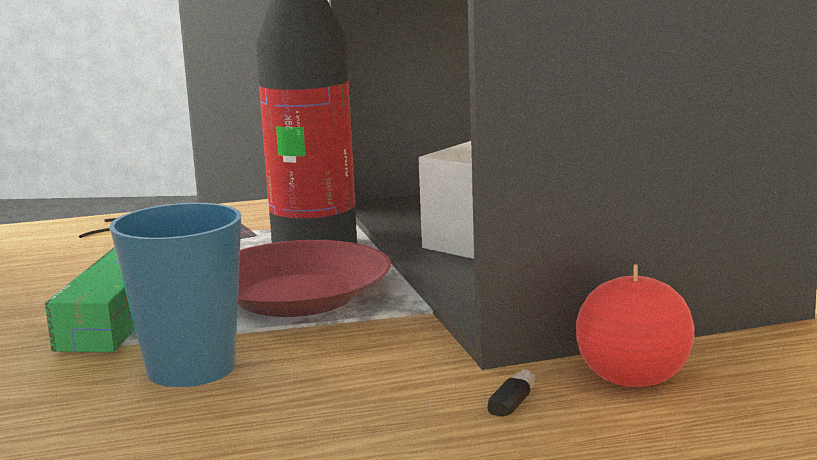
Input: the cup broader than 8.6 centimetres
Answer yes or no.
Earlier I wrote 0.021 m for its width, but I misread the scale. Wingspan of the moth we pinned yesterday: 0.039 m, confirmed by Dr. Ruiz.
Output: no
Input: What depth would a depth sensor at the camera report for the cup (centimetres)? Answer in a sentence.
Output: Along the camera's viewing axis, the cup is 71.7 centimetres out.
